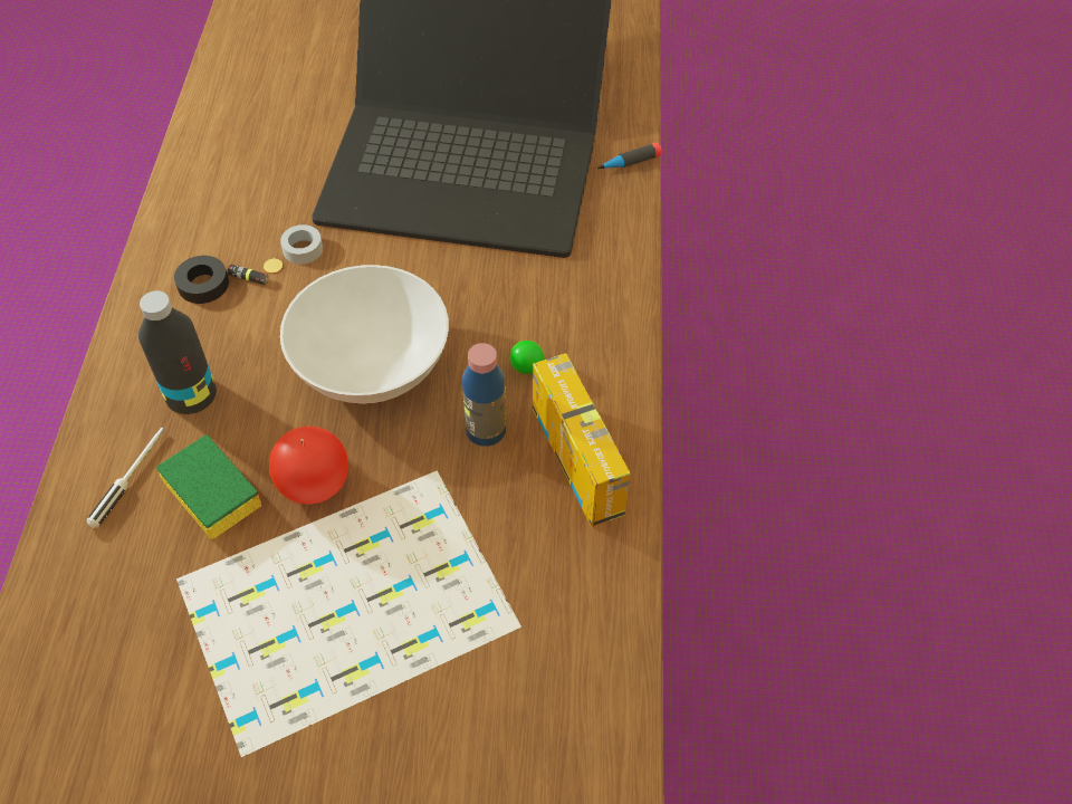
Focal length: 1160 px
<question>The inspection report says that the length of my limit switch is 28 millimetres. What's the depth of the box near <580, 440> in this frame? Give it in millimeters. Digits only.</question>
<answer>1213</answer>
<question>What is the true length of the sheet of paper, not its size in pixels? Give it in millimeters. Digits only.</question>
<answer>297</answer>
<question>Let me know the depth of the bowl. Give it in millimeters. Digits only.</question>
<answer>1400</answer>
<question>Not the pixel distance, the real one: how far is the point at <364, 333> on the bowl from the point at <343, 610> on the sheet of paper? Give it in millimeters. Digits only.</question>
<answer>361</answer>
